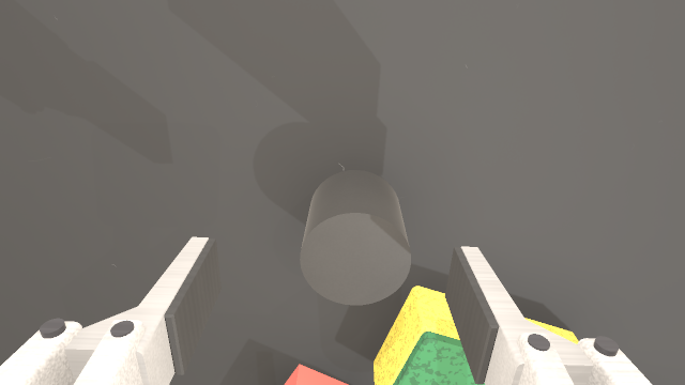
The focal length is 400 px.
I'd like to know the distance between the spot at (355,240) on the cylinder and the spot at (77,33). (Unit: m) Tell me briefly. Looks like 0.128 m.
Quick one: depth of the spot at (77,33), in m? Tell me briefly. That's 0.149 m.
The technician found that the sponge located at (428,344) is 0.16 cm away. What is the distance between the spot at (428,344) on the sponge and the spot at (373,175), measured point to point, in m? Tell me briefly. Roughly 0.072 m.
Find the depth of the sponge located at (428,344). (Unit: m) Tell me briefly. It looks closer to 0.162 m, so I'd double-check that 0.16 cm.
